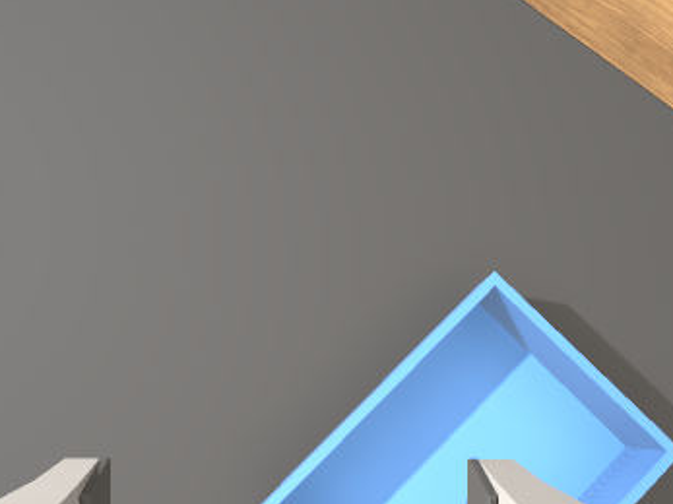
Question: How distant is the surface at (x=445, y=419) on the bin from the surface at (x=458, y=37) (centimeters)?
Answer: 23

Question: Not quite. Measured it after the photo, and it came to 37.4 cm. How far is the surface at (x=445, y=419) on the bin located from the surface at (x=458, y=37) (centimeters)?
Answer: 37.4

